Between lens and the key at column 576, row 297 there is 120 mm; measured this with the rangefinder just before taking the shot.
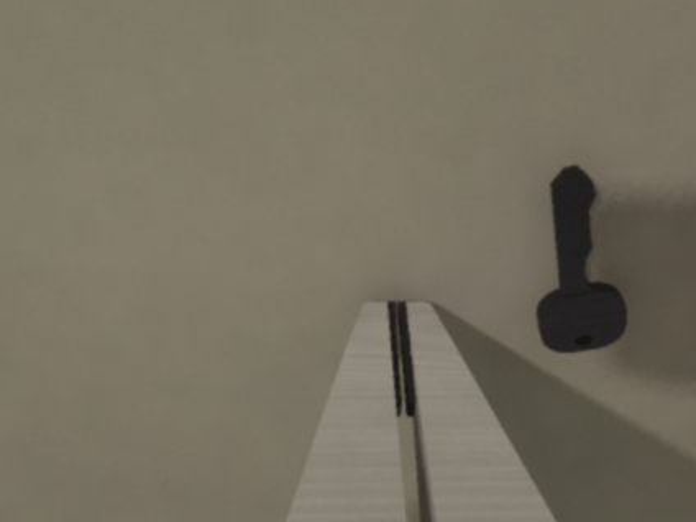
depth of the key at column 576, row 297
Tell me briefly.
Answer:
According to the information above, 120 mm.
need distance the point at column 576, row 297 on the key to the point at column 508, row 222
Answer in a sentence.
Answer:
I get 26 mm.
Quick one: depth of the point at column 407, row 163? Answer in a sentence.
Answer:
That's 105 mm.
